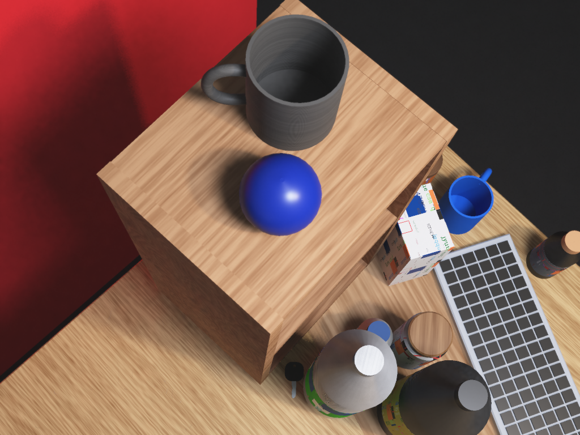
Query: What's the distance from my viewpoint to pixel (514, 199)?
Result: I'd say 2046 mm.
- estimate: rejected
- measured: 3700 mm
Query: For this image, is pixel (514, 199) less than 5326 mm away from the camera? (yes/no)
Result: yes
